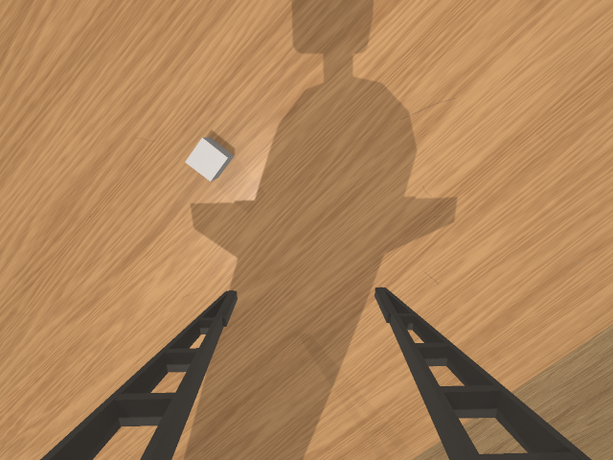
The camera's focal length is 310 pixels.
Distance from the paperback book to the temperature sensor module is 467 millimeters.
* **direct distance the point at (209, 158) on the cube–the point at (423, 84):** 131 millimeters
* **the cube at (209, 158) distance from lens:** 172 millimeters
